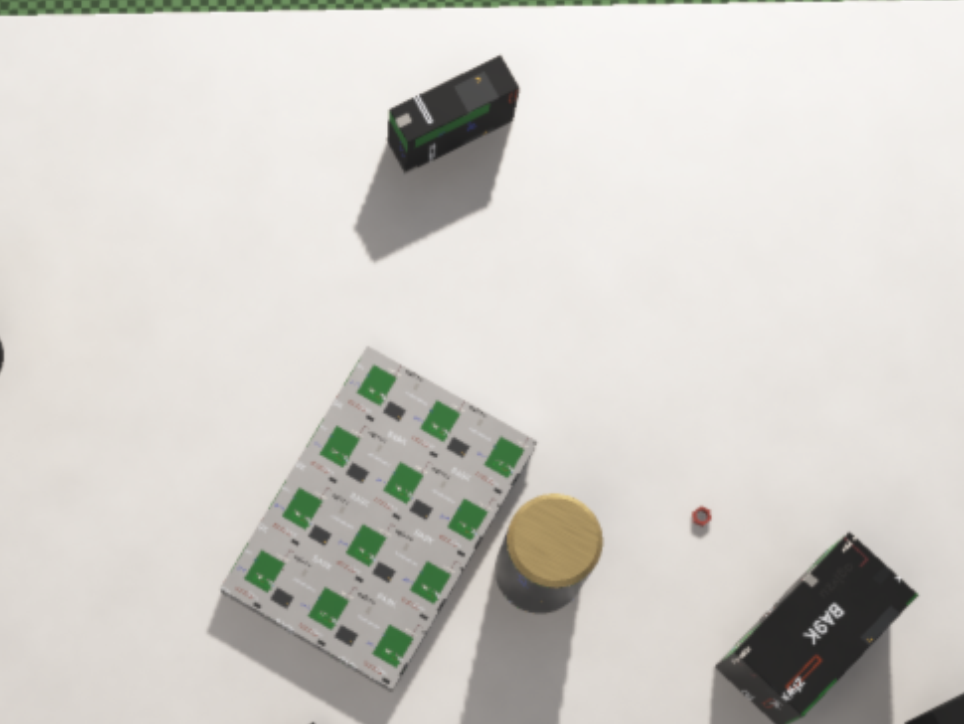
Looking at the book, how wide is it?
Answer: For the book, the width is 0.5 ft.
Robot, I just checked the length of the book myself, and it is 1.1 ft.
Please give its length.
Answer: Along its longest axis, the book measures 1.1 ft.
